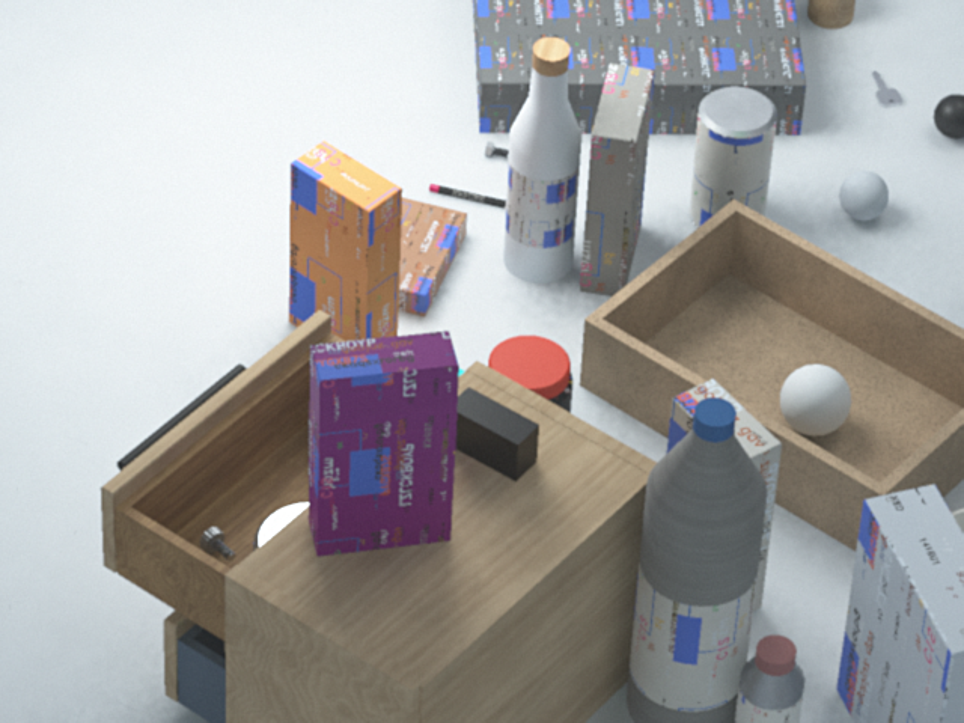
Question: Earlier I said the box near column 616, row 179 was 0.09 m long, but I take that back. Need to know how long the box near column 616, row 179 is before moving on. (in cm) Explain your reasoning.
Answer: Distance ≈ 344.7 cm
Endpoints: (606, 294), (626, 67)
Size in the image = √((626 − 606)² + (294 − 67)²) = 228 px
Focal length ≈ 4120 px
True size = distance × size in the image / focal length = 344.7 × 228 / 4120 = 19.1 cm
